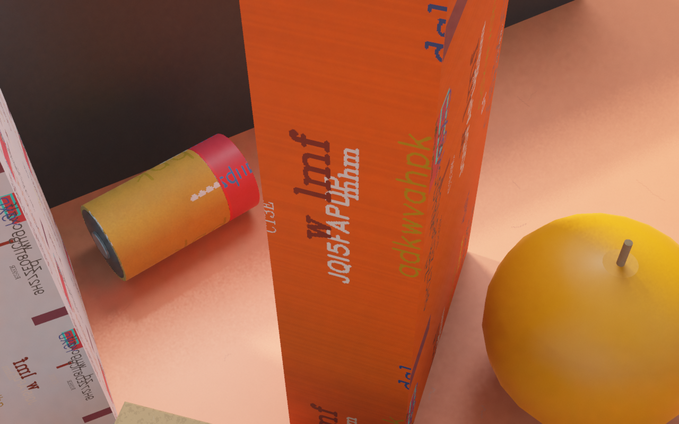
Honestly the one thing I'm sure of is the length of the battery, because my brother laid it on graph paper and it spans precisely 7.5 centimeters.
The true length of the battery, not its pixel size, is 7.5 centimeters.
